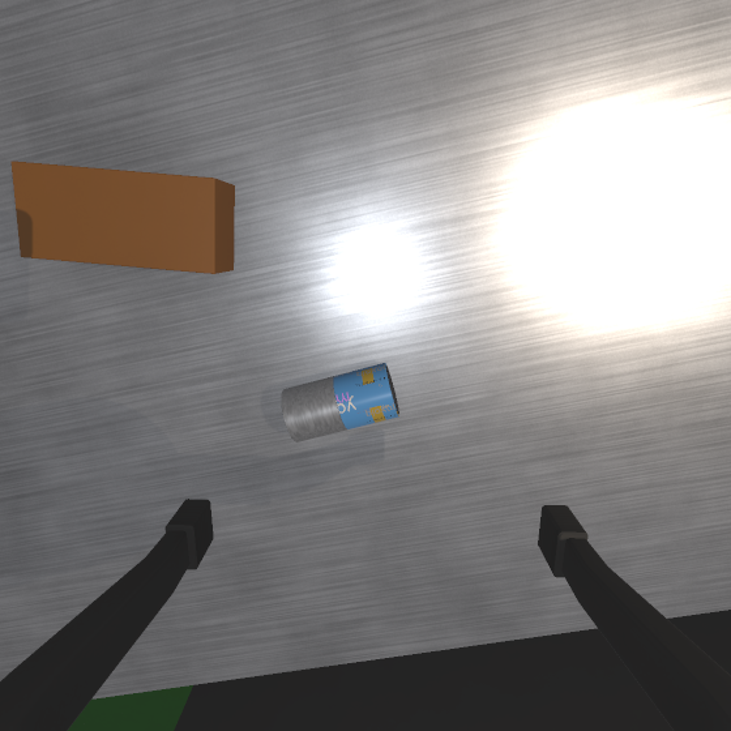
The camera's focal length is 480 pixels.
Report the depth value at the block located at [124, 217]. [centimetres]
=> 19.2 cm
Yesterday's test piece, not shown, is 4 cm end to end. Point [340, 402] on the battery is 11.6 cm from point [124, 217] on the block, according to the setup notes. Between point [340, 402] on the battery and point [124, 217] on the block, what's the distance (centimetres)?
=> 11.6 cm
